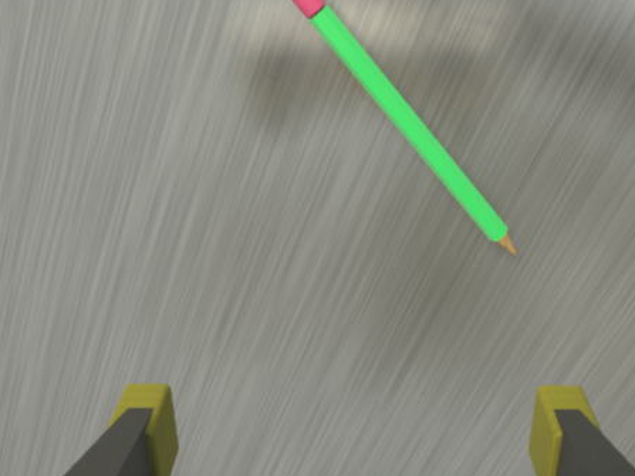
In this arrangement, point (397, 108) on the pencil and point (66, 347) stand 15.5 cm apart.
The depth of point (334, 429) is 28 cm.
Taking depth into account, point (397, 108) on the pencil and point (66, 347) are 15.5 cm apart.
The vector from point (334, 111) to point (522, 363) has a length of 11.8 cm.
